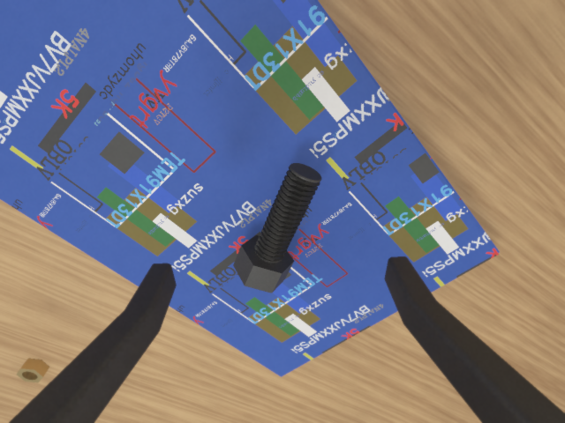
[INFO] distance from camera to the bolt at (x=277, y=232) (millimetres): 154
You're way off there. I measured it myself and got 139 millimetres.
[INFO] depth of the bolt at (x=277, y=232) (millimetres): 139
